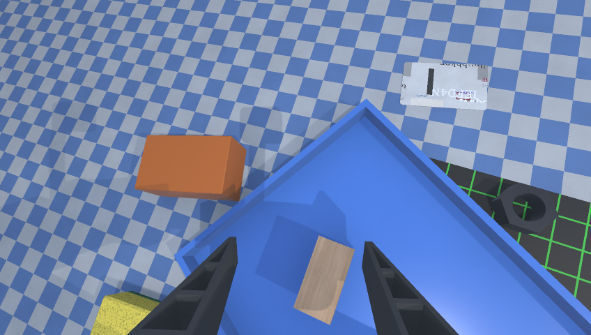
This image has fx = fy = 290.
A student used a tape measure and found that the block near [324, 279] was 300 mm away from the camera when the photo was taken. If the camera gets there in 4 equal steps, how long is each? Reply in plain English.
Going by the figure you gave, it's 75 mm.
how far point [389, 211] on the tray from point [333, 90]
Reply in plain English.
Straight line: 195 mm.
